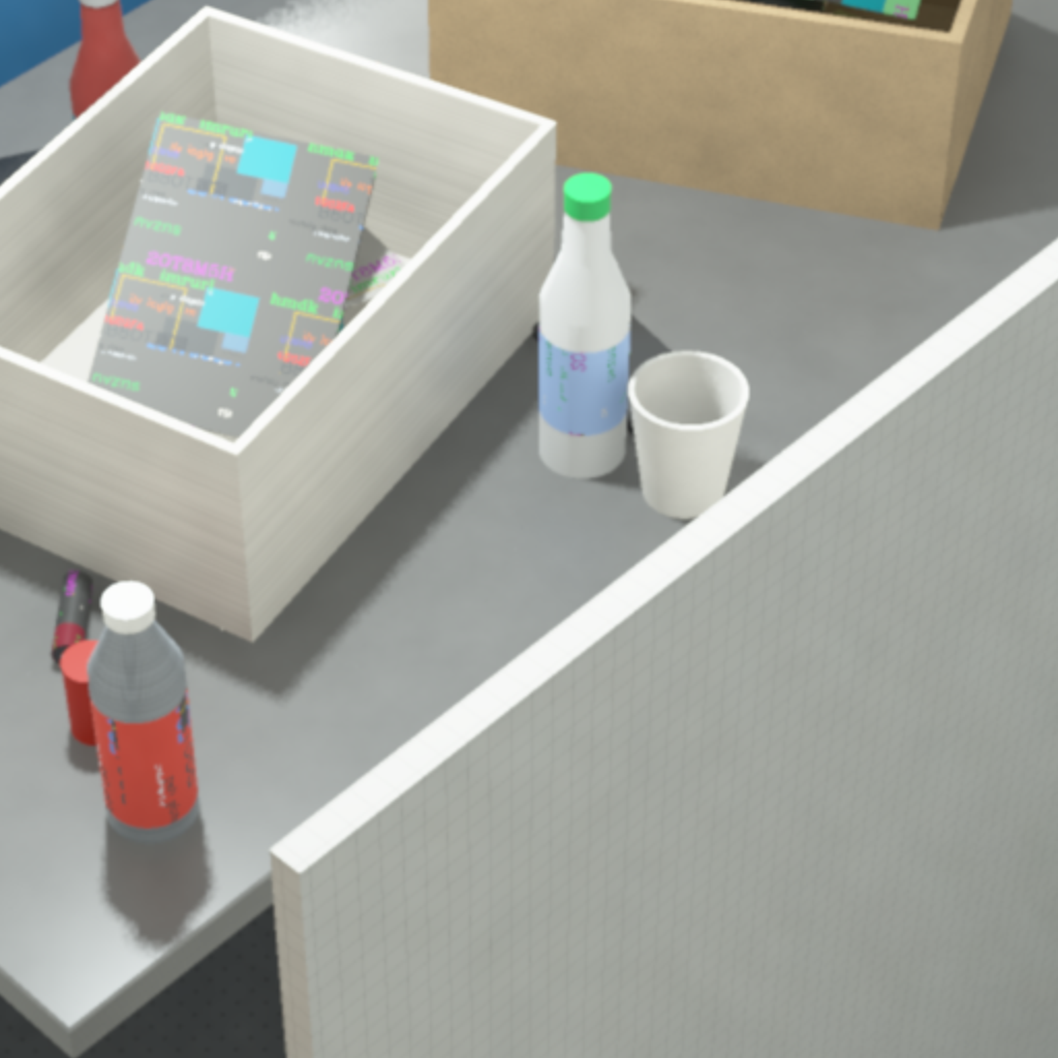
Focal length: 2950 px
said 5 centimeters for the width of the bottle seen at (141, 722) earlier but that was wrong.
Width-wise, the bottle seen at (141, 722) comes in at 6 centimeters.
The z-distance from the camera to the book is 207 centimeters.
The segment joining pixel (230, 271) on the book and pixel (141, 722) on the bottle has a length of 42 centimeters.
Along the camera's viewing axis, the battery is 197 centimeters out.
